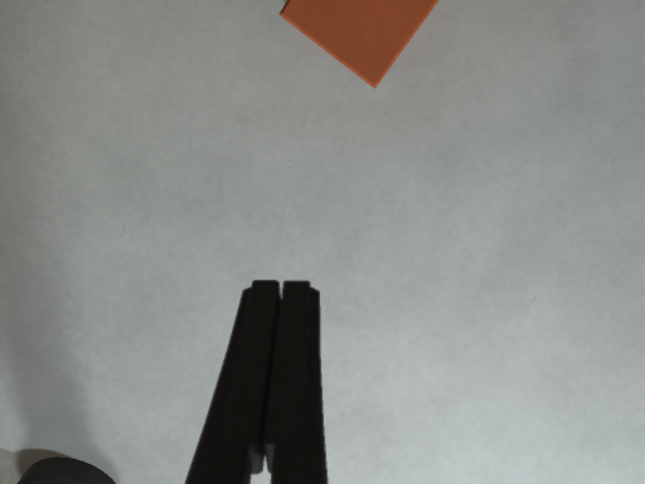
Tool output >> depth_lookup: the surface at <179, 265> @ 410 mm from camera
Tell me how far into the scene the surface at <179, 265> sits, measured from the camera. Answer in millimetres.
410 mm
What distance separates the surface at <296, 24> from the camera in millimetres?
approximately 262 mm
